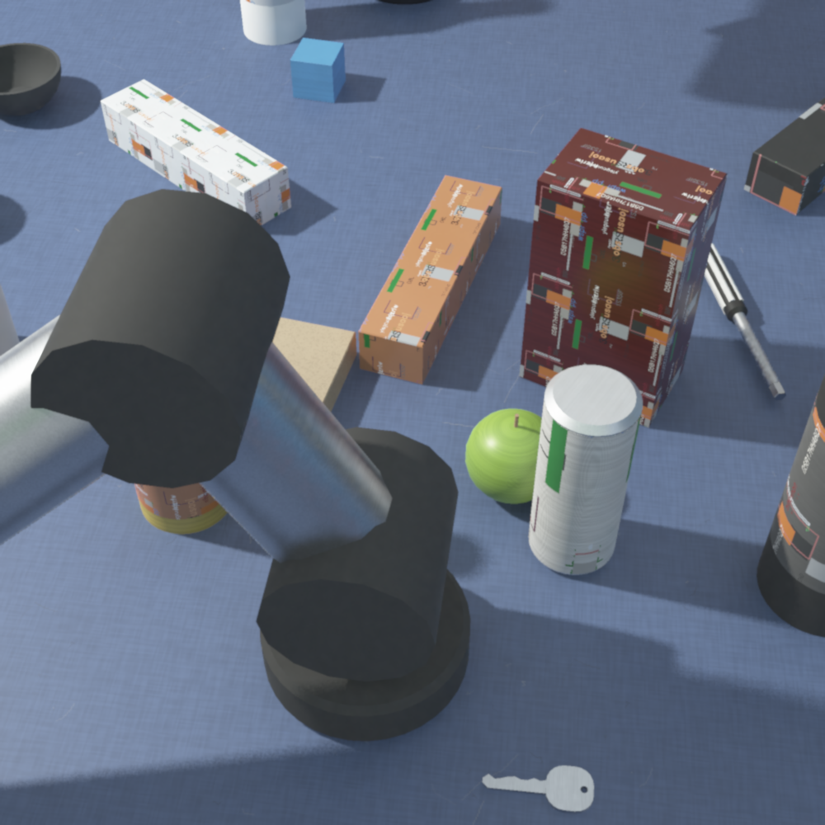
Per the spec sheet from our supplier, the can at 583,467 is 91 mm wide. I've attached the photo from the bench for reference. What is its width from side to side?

91 mm

